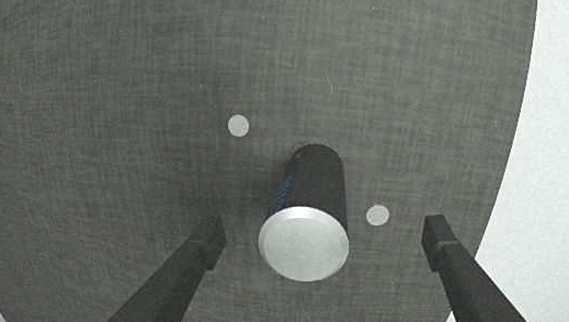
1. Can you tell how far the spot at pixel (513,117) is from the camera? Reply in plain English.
Maybe 240 millimeters.
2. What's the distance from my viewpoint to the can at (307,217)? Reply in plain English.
Around 159 millimeters.
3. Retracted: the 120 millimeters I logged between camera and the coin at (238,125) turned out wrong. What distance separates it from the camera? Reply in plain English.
288 millimeters, roughly.
